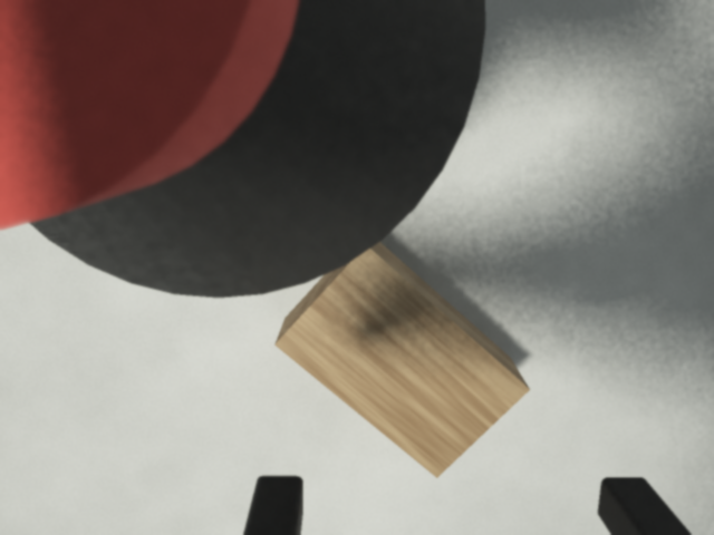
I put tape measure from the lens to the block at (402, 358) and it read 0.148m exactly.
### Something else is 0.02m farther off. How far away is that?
0.168m

